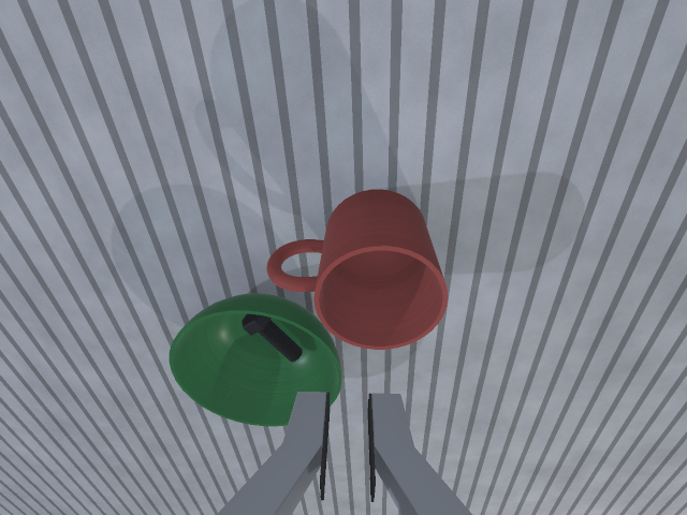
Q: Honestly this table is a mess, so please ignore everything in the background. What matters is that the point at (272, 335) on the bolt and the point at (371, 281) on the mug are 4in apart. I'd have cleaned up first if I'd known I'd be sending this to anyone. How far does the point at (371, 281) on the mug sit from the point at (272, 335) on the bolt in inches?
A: 4in
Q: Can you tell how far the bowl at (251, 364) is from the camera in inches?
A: 14in
